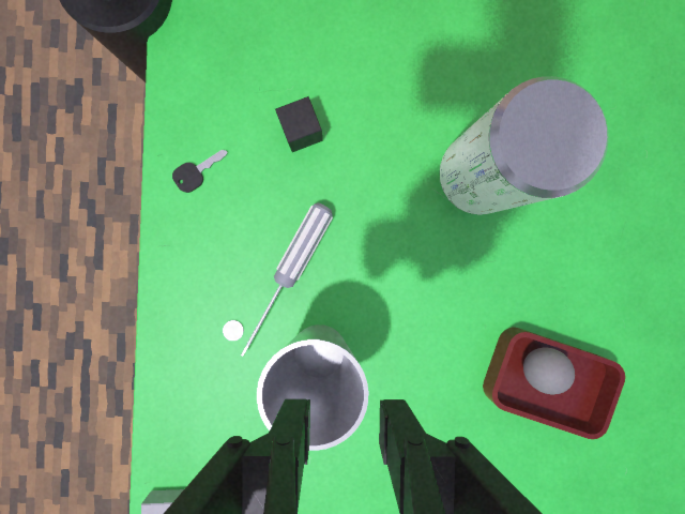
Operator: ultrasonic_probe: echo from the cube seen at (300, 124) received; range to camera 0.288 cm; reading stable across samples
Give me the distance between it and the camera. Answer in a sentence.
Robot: I think there's been a mix-up: it looks like 0.288 meters, not 0.288 cm.
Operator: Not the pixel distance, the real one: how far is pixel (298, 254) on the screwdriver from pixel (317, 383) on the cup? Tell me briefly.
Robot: approx 0.114 meters
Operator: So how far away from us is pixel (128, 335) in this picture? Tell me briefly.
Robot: 0.926 meters or so.
